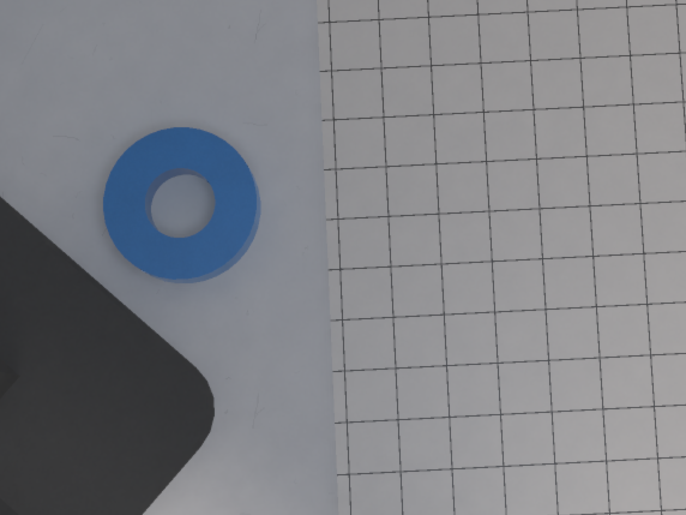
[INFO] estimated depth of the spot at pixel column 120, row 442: 0.862 meters.
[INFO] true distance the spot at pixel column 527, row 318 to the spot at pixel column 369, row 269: 0.076 meters.
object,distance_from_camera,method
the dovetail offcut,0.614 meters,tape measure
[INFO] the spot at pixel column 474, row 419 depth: 0.863 meters.
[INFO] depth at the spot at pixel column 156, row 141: 0.867 meters.
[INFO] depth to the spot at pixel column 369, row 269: 0.873 meters.
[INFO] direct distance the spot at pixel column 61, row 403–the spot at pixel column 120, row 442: 0.032 meters.
